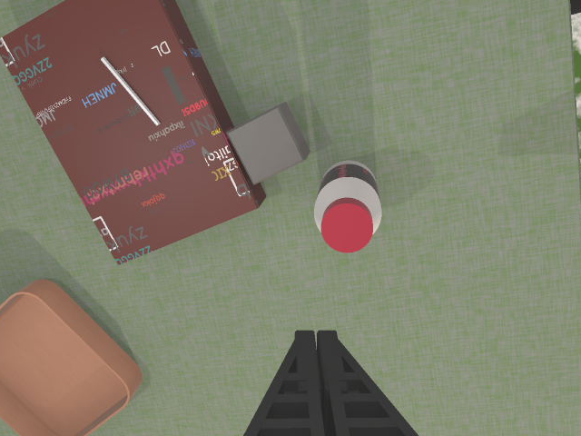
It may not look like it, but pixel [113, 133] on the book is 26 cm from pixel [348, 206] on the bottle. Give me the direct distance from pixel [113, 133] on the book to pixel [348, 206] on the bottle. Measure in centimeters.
26 cm

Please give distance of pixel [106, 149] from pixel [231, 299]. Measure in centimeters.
roughly 22.3 cm

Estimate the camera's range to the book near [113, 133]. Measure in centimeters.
roughly 48.2 cm

